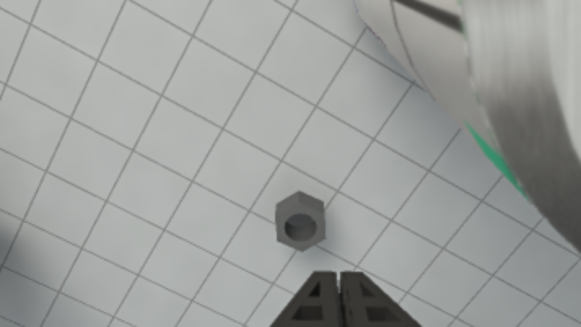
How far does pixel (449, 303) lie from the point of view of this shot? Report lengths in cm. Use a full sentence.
The depth of pixel (449, 303) is 17.9 cm.
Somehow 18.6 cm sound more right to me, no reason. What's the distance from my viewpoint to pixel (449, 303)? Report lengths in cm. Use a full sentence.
The distance between the lens and pixel (449, 303) is 17.9 cm.
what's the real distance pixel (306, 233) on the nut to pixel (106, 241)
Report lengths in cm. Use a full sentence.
The 3D distance between pixel (306, 233) on the nut and pixel (106, 241) comes to 7 cm.
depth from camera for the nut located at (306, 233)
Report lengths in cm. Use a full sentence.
The camera is separated from the nut located at (306, 233) by 16.3 cm.
